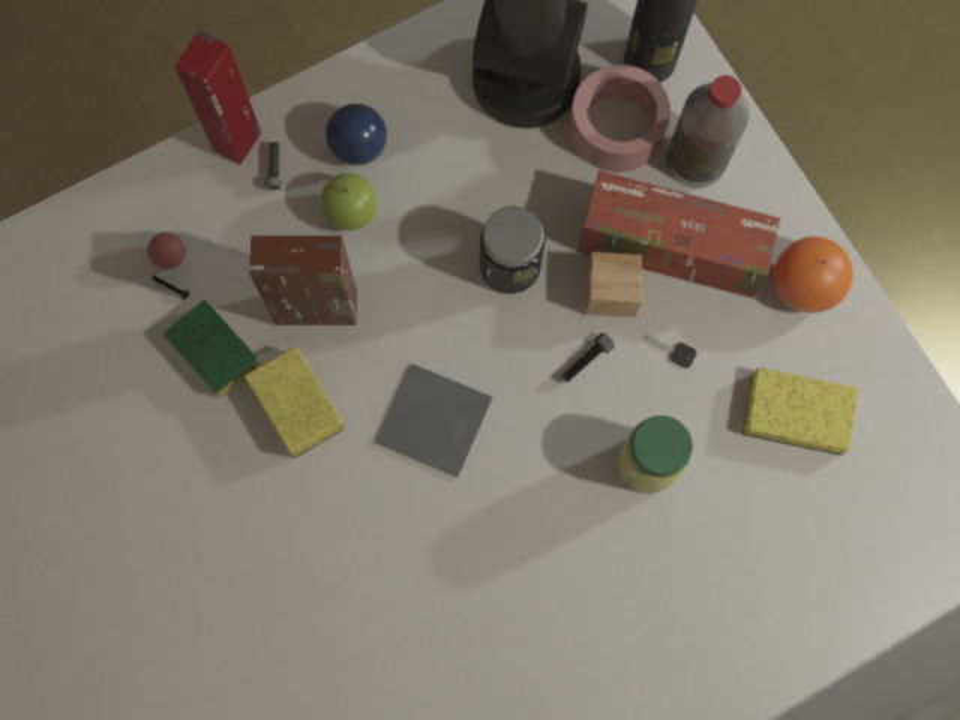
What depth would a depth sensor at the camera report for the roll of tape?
1.39 m.

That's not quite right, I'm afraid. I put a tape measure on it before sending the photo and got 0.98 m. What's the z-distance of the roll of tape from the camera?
0.98 m.

